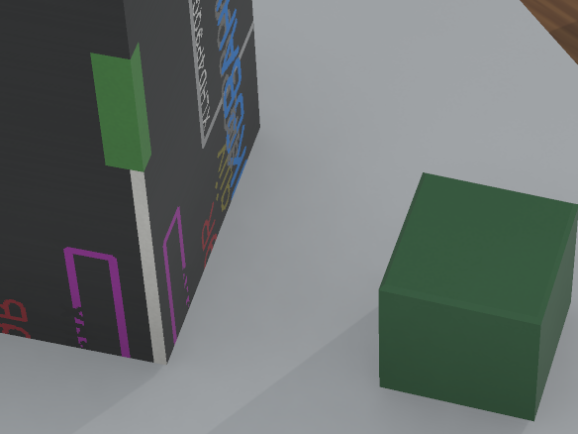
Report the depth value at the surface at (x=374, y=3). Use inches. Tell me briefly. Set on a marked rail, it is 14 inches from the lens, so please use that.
According to the information above, 14 inches.
